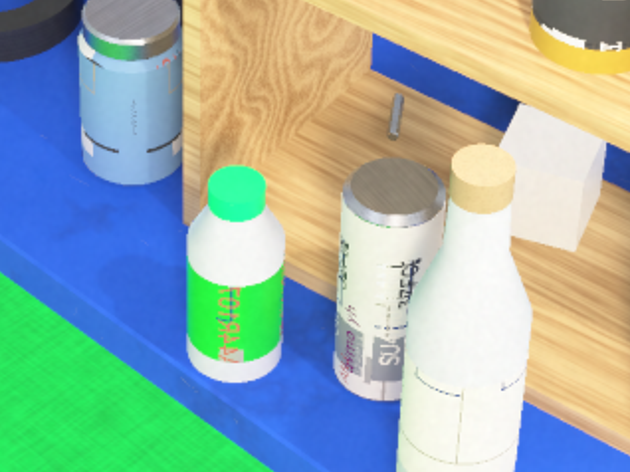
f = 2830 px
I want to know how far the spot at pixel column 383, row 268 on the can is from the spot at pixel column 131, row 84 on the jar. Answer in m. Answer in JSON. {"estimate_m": 0.22}
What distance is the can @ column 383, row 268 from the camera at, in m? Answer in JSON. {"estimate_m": 1.45}
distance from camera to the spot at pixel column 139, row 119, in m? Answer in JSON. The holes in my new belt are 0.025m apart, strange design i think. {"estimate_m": 1.6}
